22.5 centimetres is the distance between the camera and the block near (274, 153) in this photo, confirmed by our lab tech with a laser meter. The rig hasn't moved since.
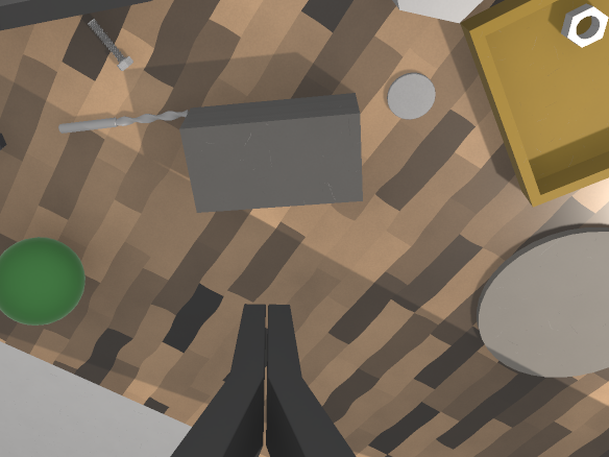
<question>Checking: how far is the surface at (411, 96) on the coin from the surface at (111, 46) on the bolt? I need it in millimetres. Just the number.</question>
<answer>126</answer>
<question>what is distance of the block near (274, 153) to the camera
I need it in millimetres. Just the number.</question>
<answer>225</answer>
